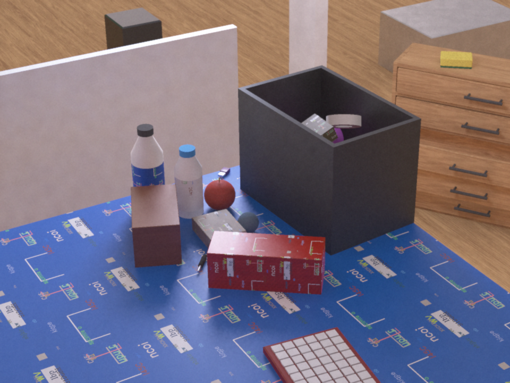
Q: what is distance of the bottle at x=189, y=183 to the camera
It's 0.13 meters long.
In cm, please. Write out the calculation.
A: Real size ~ 13.0 cm, as given
Endpoints: (186, 144), (190, 218)
Apparent size = sqrt((190 - 186)**2 + (218 - 144)**2) = 74 px
Focal length ~ 1080 px
Depth = focal length * real size / apparent size = 1080 * 13.0 / 74 = 189.7 cm
